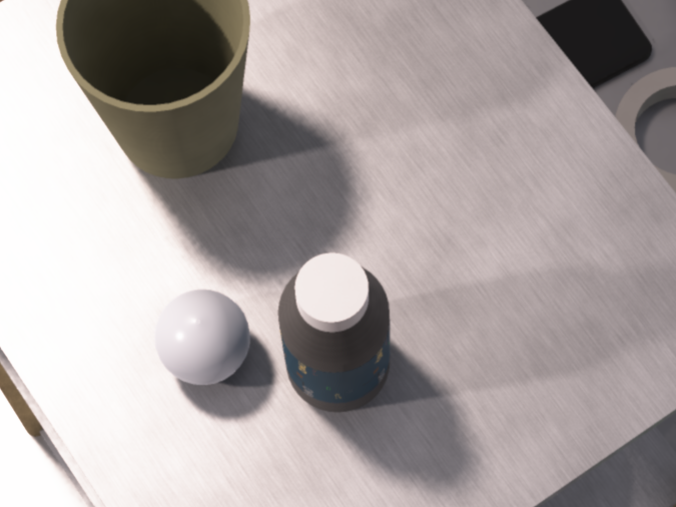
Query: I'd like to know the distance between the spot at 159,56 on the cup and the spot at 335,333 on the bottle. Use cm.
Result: 19.7 centimetres
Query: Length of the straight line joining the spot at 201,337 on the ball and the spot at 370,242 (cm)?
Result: 10.3 centimetres
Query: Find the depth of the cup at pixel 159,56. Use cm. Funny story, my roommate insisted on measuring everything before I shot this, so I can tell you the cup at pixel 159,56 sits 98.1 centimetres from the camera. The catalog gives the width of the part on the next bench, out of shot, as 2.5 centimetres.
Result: 98.1 centimetres
